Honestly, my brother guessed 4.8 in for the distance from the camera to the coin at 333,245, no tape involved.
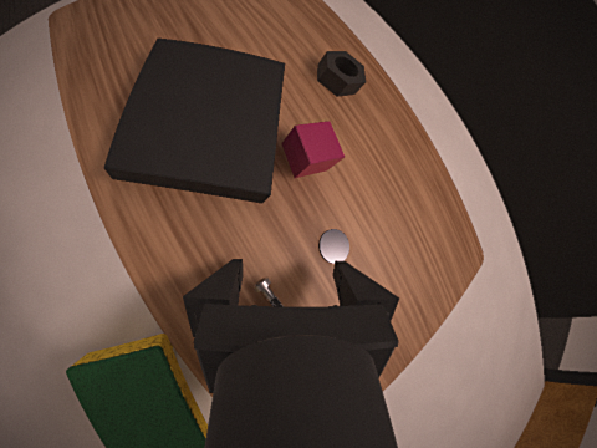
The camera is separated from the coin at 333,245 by 7.4 in.
